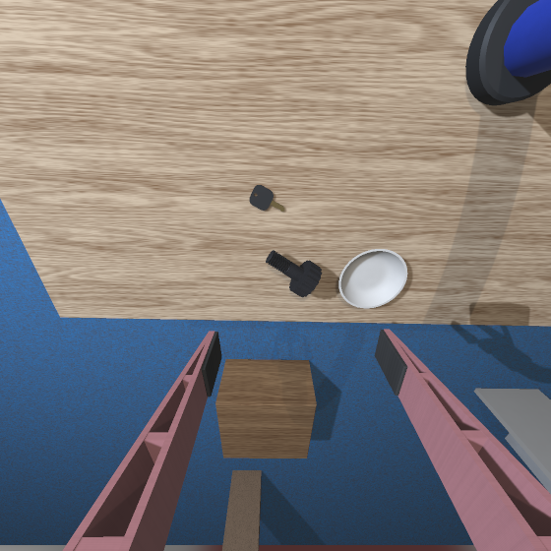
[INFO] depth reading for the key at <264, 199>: 11 in
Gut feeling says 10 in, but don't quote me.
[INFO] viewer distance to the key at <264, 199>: 11 in
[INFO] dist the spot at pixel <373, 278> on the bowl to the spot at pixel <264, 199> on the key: 8 in
